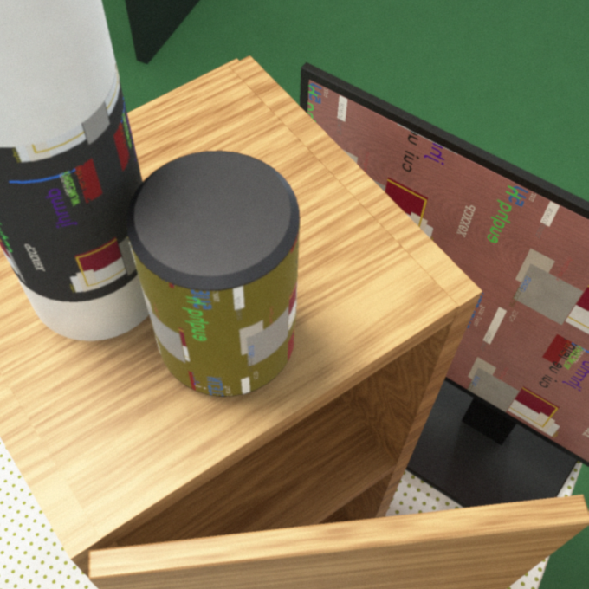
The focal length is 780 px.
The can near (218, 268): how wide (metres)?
approx. 0.07 metres
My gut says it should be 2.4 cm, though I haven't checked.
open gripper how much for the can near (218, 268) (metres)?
approx. 0.07 metres
